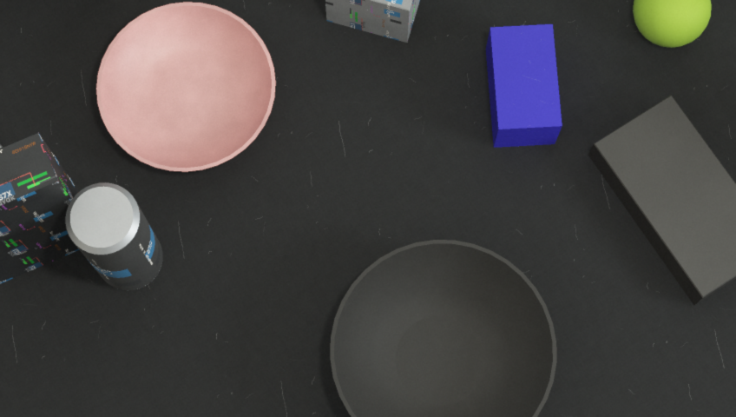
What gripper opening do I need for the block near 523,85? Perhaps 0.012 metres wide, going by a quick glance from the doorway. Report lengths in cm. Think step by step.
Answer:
Distance from the camera ≈ 119.4 cm
Edges: (488, 88), (557, 82)
Apparent size = √((557 − 488)² + (88 − 82)²) = 69 px
Focal length ≈ 1510 px
Real size = distance from the camera × apparent size ÷ focal length = 119.4 × 69 ÷ 1510 = 5.5 cm
